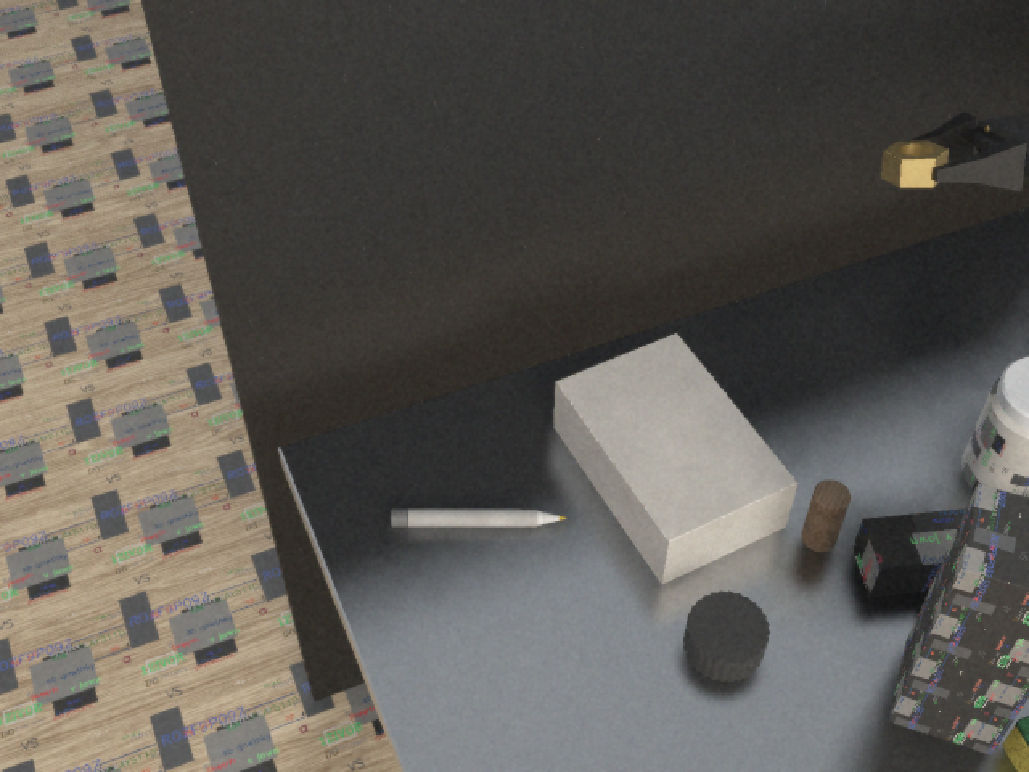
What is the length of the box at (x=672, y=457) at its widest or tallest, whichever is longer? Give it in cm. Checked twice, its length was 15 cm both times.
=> 15 cm
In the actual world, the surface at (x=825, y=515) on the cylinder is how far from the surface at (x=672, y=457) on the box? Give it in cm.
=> 10 cm
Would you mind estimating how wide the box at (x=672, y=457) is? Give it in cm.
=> 10 cm
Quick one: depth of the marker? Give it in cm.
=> 87 cm
